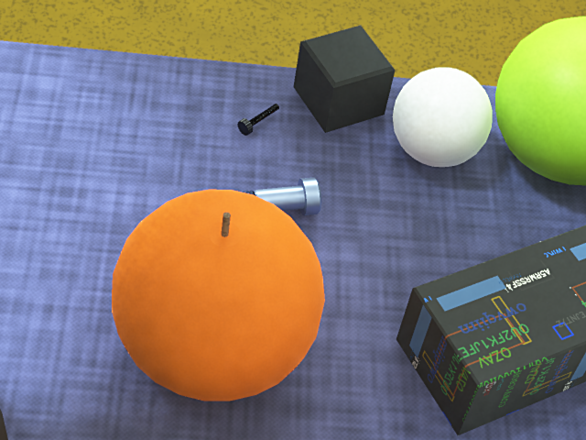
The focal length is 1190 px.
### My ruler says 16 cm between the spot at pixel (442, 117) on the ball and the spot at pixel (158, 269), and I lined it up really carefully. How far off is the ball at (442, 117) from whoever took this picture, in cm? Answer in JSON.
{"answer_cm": 50.3}

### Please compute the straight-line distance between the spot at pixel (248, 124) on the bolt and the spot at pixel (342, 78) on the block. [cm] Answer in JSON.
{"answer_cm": 4.7}

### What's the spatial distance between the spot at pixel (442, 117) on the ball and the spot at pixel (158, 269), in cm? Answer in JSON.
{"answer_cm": 16}

